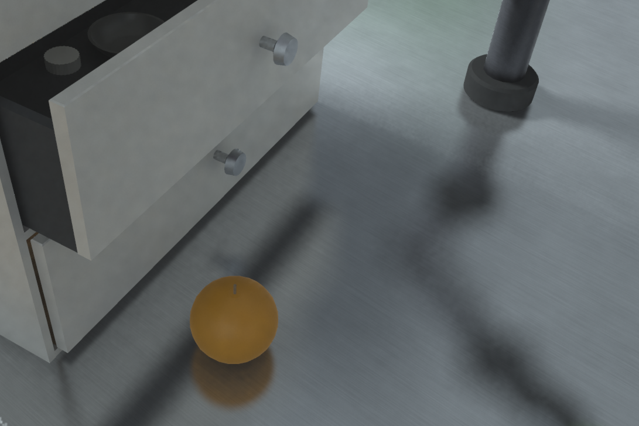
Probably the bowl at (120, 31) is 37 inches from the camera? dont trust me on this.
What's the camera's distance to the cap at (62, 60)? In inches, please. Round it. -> Roughly 27 inches.
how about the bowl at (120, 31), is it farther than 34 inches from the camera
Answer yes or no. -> no
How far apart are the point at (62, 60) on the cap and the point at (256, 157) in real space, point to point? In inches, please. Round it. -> Just about 10 inches.
